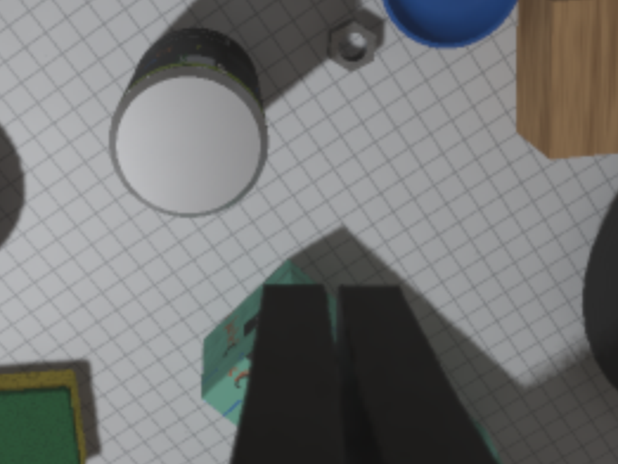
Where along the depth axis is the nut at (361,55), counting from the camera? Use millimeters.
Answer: 444 mm
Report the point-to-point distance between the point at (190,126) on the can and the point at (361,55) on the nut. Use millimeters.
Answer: 140 mm
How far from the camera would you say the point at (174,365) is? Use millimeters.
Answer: 527 mm
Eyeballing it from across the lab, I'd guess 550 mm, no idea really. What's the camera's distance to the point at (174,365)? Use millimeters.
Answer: 527 mm
